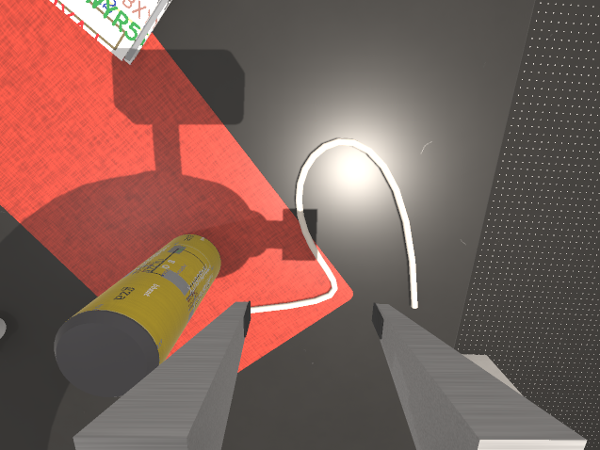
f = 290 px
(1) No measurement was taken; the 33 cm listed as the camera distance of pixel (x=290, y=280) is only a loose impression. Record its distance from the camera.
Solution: 28 cm.
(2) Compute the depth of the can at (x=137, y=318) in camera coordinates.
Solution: 14.6 cm.
